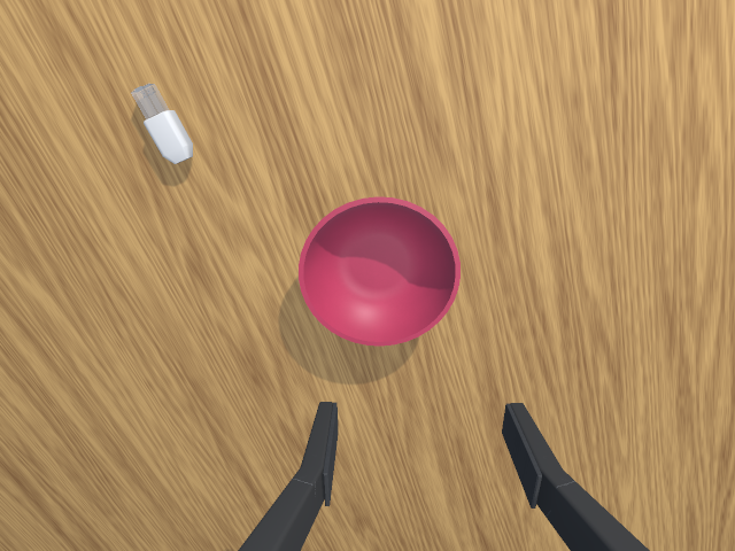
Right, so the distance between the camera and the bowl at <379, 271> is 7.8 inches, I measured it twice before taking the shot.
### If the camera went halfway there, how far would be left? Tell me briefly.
That comes to 3.9 inches.

